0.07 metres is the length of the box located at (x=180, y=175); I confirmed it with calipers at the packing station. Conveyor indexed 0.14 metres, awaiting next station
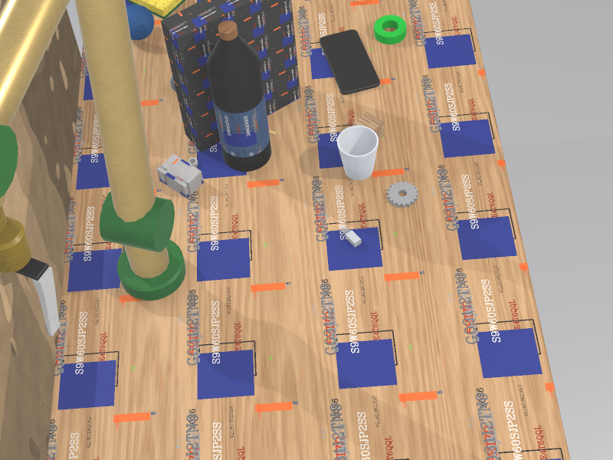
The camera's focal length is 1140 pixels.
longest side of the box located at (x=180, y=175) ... 0.07 metres
